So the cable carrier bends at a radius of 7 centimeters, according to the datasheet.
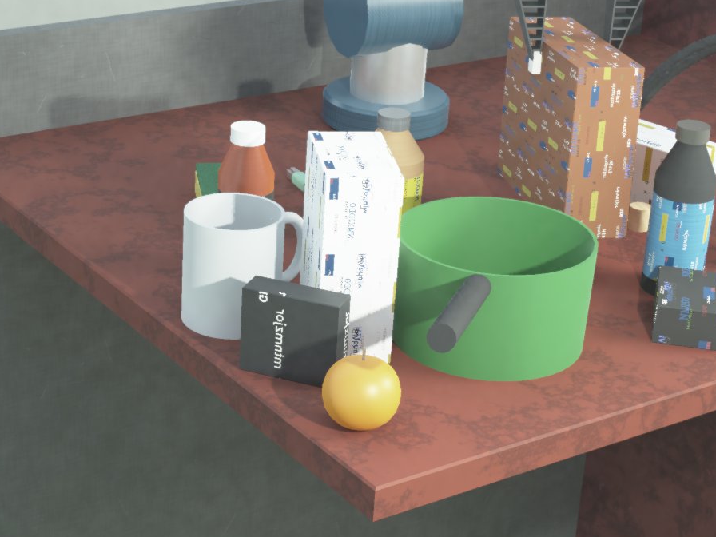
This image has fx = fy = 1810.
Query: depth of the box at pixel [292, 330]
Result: It's 144 centimeters away.
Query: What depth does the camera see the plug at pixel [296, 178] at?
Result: The depth is 184 centimeters.
